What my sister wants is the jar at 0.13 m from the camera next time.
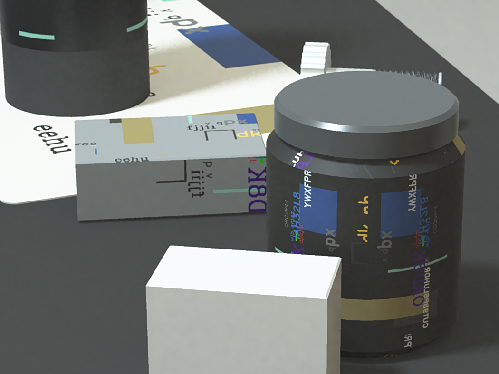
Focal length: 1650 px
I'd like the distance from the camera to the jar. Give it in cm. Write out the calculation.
True size ≈ 12.5 cm
Endpoints: (365, 71), (365, 358)
Apparent size = 358 − 71 = 287 px
Depth = focal length × true size ÷ apparent size = 1650 × 12.5 ÷ 287 = 71.9 cm
